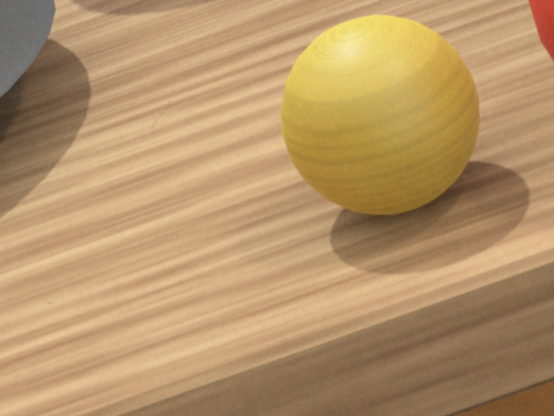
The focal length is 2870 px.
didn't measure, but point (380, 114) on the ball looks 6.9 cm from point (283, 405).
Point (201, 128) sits 69.1 cm from the camera.
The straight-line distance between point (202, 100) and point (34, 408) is 13.2 cm.
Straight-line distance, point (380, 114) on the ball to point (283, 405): 6.3 cm.
